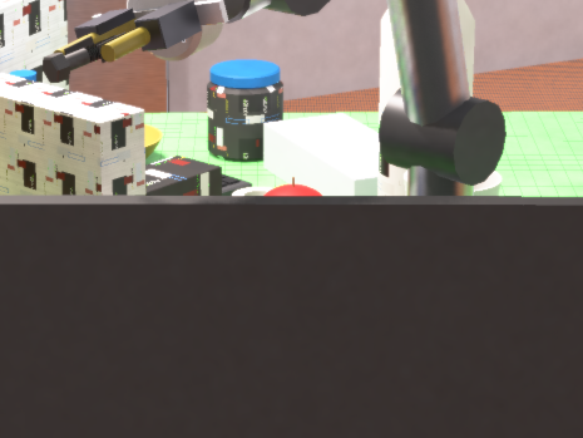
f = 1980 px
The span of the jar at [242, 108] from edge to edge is 0.09 m.
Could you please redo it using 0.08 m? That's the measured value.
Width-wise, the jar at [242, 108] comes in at 0.08 m.
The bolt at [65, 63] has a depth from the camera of 1.3 m.
